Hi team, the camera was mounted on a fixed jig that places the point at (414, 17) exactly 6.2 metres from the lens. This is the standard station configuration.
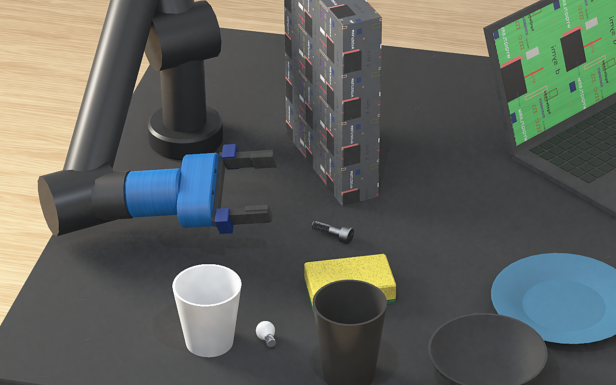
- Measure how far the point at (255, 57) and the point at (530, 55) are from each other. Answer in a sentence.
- Going straight from the point at (255, 57) to the point at (530, 55) covers 0.65 metres.
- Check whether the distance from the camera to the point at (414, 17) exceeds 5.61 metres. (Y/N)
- Y
